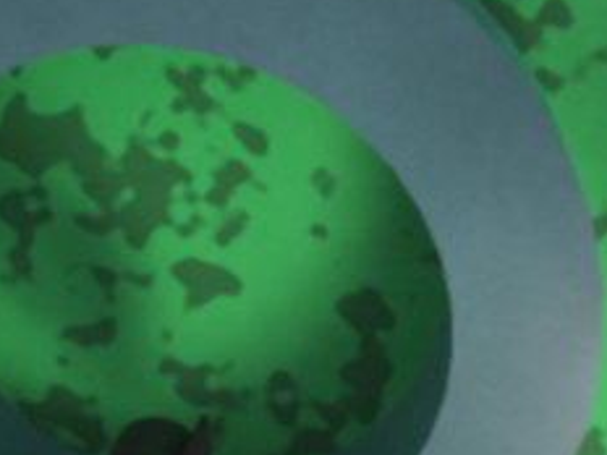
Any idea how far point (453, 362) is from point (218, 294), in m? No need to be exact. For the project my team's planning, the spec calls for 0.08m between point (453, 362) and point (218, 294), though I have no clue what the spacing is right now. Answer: 0.04m
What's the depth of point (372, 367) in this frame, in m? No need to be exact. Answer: 0.17m
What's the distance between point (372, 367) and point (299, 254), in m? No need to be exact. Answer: 0.02m
